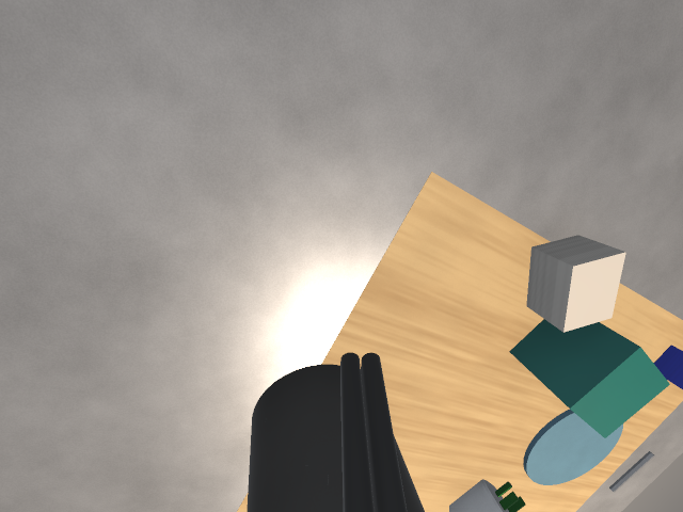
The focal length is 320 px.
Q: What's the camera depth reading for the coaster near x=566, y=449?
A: 28.5 cm
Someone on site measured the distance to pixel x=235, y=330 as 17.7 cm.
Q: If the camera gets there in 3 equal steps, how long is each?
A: 5.9 cm
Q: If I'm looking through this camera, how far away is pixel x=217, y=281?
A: 16.4 cm
